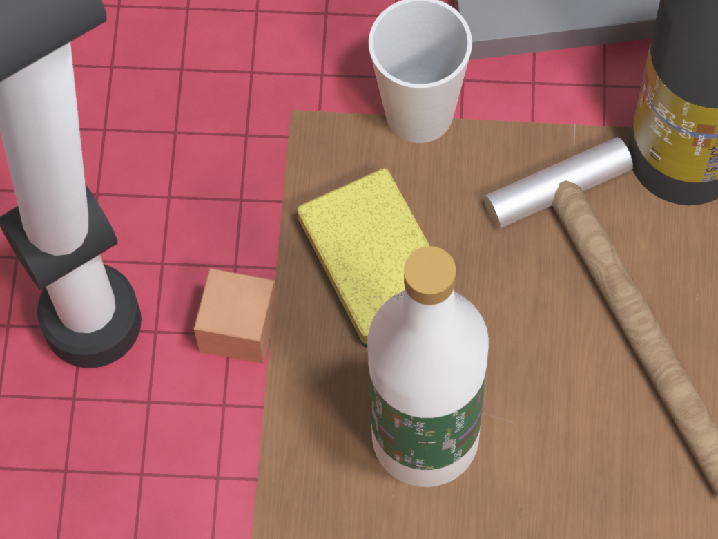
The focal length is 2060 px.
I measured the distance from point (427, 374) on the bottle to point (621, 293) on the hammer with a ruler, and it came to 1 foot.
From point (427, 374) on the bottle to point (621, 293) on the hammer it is 1 foot.
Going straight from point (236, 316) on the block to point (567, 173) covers 1 foot.
